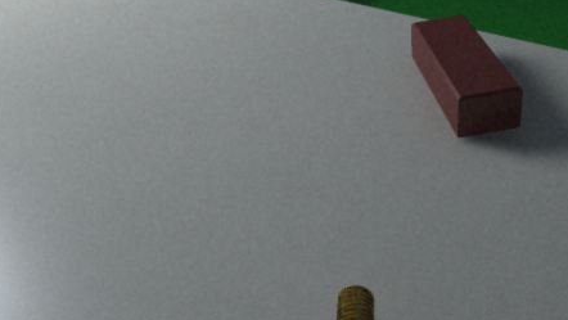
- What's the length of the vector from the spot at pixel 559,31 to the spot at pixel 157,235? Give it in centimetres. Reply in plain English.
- The spot at pixel 559,31 and the spot at pixel 157,235 are 171 cm apart.
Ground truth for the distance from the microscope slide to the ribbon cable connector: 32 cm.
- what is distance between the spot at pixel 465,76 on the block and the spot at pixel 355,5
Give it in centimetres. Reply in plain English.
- Measured in 3D, the distance from the spot at pixel 465,76 on the block to the spot at pixel 355,5 is 15 cm.
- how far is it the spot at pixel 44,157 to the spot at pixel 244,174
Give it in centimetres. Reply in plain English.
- The Euclidean distance from the spot at pixel 44,157 to the spot at pixel 244,174 measures 11 cm.
